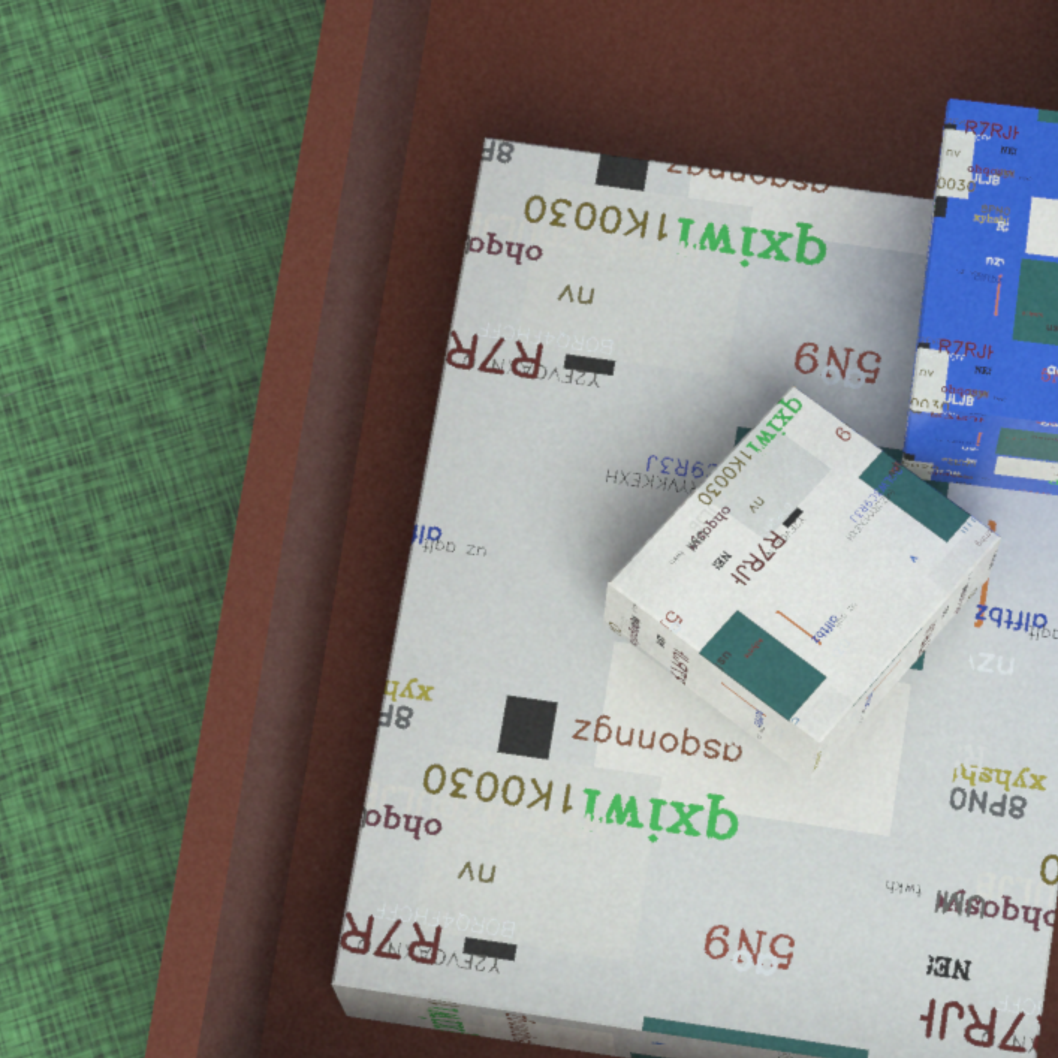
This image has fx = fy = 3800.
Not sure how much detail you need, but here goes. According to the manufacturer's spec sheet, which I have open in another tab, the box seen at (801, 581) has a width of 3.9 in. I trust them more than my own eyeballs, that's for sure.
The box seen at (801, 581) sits 52.9 in from the camera.
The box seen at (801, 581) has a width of 3.9 in.
